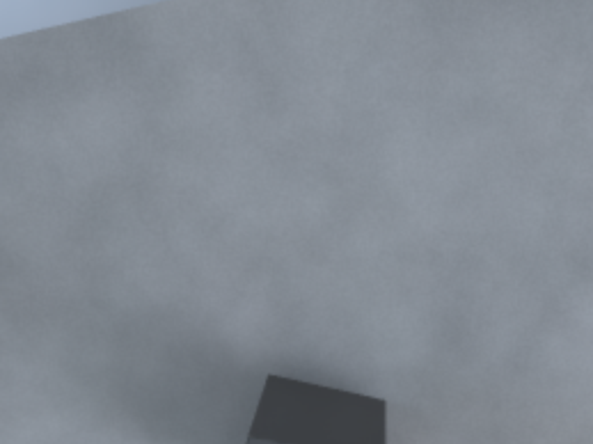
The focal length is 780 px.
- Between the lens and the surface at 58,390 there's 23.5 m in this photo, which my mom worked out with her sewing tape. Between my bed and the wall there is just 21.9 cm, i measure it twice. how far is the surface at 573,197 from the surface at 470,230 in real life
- About 2.9 cm
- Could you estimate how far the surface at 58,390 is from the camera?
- That 23.5 m doesn't fit this picture. I'd estimate 23.5 cm.
